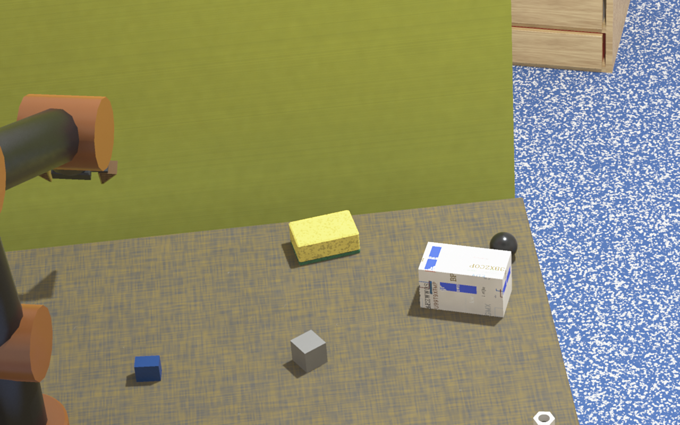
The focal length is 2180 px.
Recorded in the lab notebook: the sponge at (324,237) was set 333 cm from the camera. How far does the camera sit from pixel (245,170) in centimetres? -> about 356 cm
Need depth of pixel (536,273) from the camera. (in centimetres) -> about 329 cm
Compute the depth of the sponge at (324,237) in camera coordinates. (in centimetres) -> 333 cm
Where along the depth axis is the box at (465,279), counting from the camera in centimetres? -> about 319 cm
